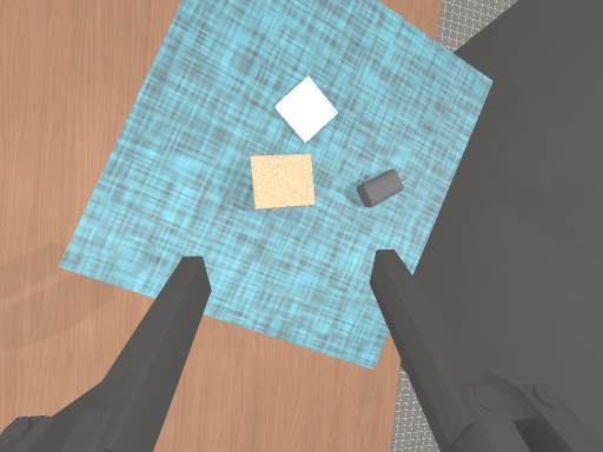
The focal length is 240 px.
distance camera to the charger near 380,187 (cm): 29
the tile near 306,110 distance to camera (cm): 29
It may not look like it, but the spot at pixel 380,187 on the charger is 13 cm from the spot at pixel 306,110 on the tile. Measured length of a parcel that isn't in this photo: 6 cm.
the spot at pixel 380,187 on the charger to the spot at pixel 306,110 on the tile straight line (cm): 13
